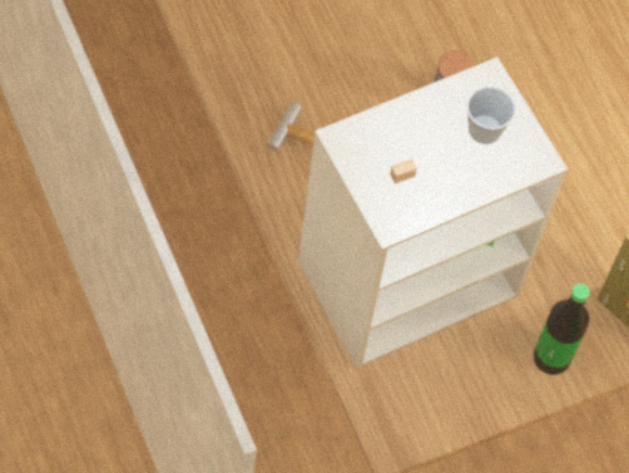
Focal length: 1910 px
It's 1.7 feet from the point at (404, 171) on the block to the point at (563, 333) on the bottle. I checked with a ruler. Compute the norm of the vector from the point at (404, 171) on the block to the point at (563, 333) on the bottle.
1.7 feet.

